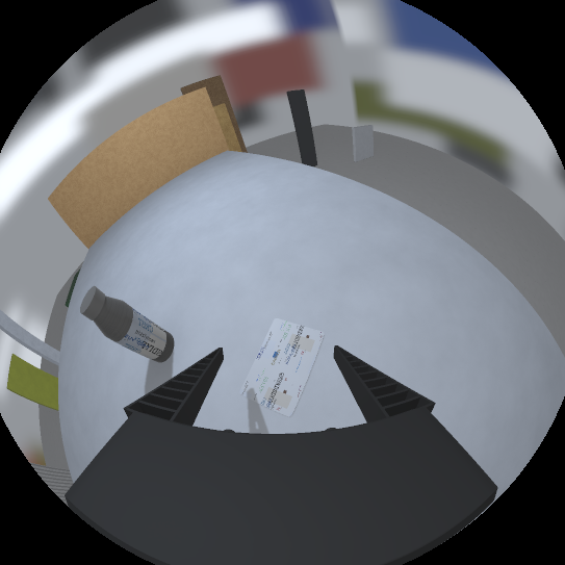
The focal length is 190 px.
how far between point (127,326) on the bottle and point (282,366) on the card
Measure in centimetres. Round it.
~16 cm

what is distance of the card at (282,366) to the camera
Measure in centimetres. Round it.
About 17 cm from the camera.

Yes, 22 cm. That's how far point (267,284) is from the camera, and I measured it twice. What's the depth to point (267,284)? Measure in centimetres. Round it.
It's 22 cm.

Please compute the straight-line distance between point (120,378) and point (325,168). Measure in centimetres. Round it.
250 cm

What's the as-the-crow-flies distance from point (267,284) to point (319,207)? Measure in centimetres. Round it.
It comes to 16 cm.

